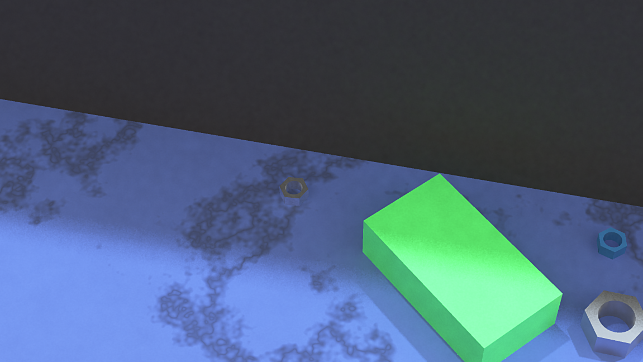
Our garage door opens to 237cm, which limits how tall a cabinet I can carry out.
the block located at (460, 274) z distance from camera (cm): 43
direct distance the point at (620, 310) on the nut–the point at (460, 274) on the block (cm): 6
